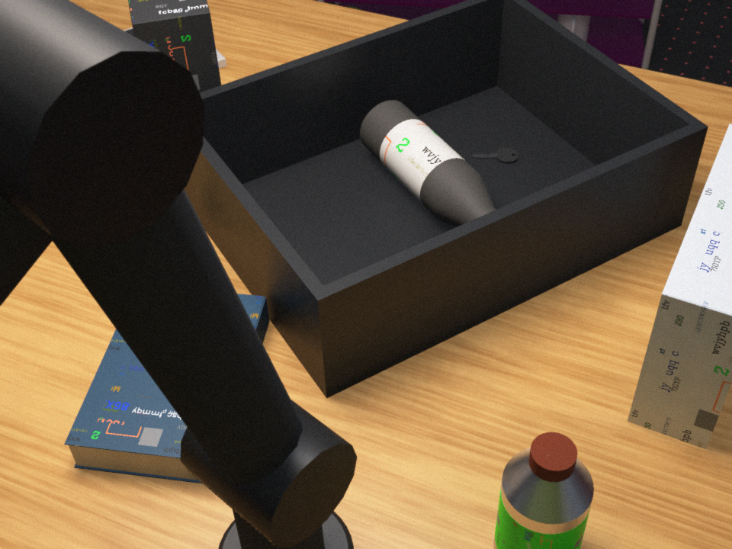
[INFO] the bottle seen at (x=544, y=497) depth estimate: 63.2 cm
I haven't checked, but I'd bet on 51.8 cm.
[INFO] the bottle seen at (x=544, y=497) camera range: 63.2 cm
